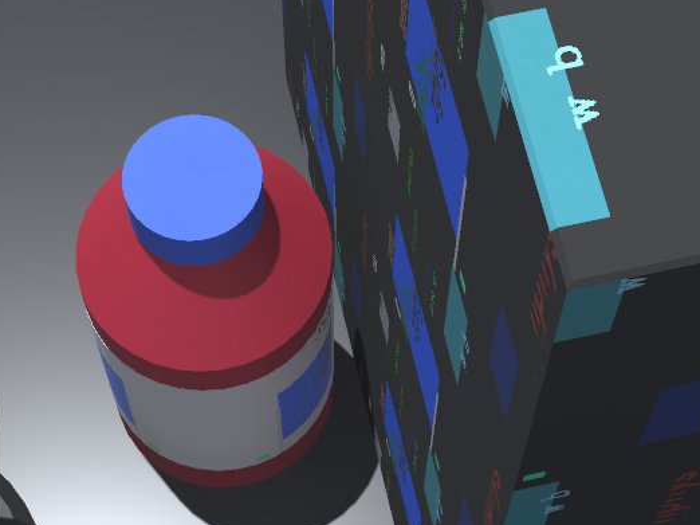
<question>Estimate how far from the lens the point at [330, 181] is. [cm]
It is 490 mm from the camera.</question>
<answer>49 cm.</answer>
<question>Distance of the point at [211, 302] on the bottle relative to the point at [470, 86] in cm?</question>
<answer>Roughly 17.4 cm.</answer>
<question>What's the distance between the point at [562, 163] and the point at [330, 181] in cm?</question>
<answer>Roughly 26.3 cm.</answer>
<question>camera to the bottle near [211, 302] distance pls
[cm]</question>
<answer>Roughly 42.4 cm.</answer>
